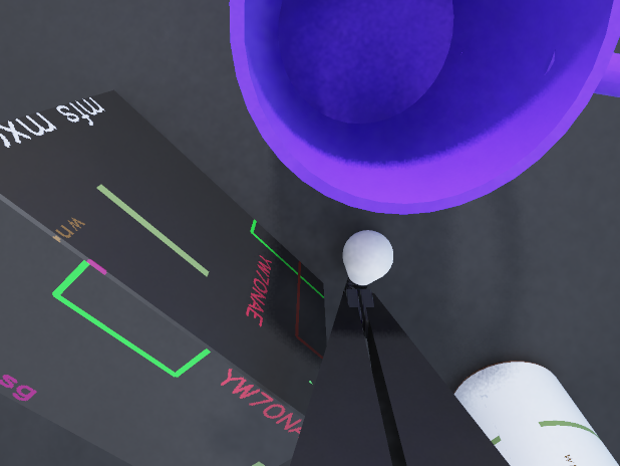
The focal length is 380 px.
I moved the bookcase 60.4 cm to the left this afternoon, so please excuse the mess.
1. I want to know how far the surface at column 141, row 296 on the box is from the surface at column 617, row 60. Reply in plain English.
About 14.2 cm.
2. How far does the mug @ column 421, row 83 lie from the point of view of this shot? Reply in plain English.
Estimated at 17.5 cm.
